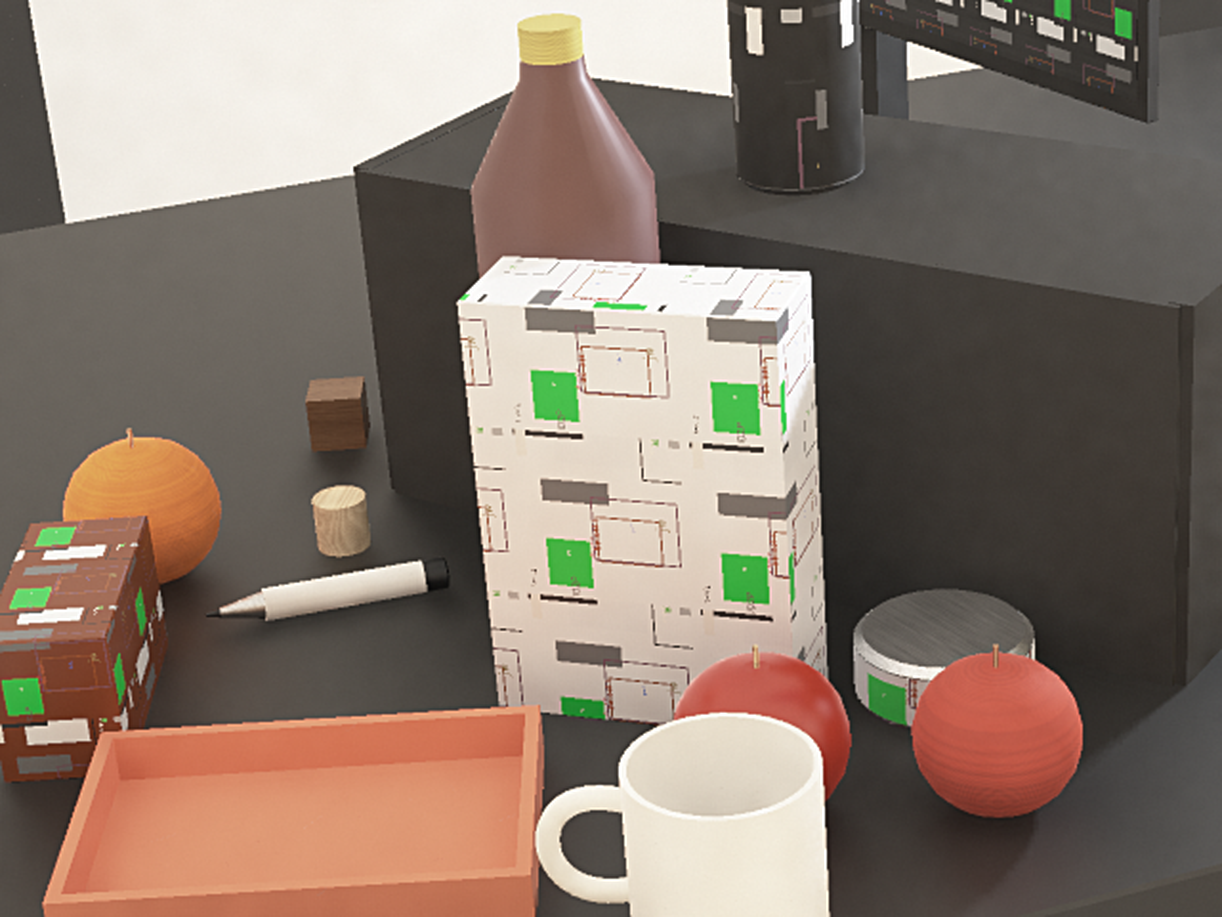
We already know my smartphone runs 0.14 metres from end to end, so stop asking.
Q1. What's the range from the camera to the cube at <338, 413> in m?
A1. 1.57 metres

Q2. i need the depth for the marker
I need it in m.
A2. 1.39 metres

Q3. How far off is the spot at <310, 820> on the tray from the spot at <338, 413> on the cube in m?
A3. 0.41 metres

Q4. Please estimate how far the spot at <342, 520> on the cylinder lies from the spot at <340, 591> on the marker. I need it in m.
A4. 0.07 metres

